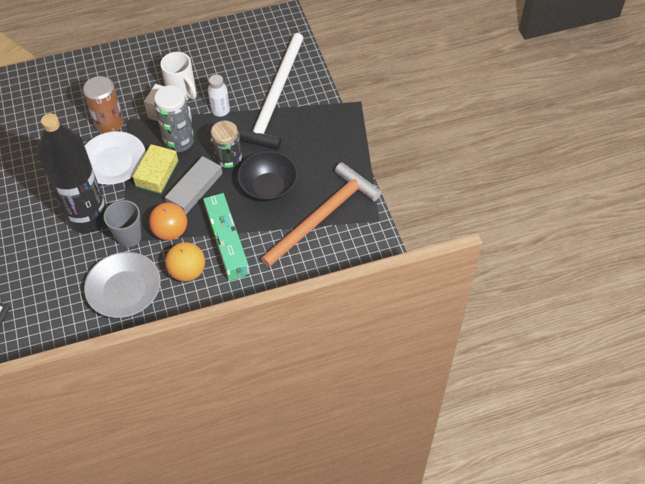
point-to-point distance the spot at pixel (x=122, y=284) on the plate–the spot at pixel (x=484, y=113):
1.76 metres.
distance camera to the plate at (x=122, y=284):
1.85 metres.
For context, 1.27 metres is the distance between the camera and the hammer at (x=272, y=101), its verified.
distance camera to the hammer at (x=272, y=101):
1.27 metres.
